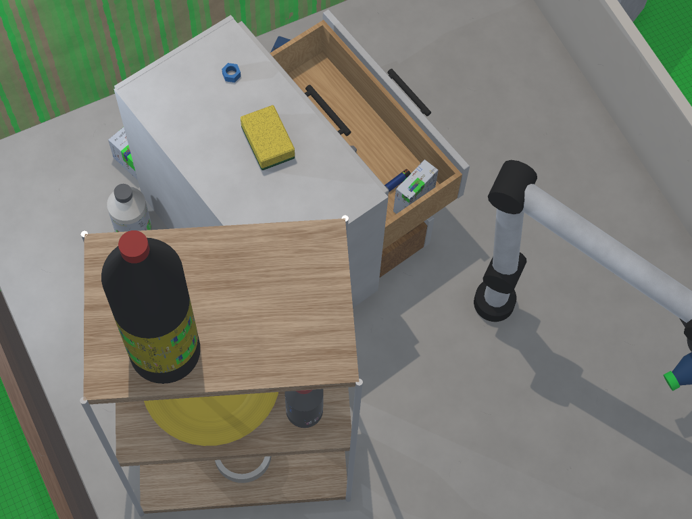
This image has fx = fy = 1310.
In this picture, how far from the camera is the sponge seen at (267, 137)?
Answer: about 198 centimeters
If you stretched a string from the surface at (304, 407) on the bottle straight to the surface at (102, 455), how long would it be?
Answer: about 52 centimeters
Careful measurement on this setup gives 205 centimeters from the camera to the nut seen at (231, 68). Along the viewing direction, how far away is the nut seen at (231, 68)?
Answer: 205 centimeters
